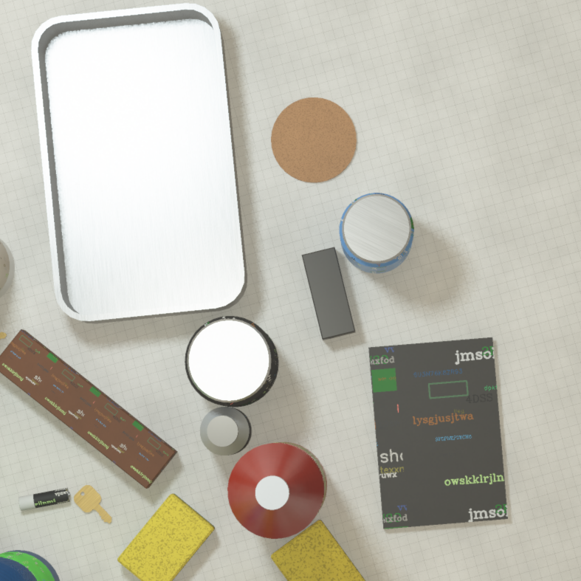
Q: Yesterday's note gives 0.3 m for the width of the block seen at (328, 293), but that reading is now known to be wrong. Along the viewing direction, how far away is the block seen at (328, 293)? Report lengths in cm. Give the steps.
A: Actual span ~ 3.3 cm
Edges: (312, 297), (344, 289)
Span in the image = sqrt((344 - 312)**2 + (297 - 289)**2) = 33 px
Focal length ~ 2730 px
Depth = focal length * actual span / span in the image = 2730 * 3.3 / 33 = 273.0 cm
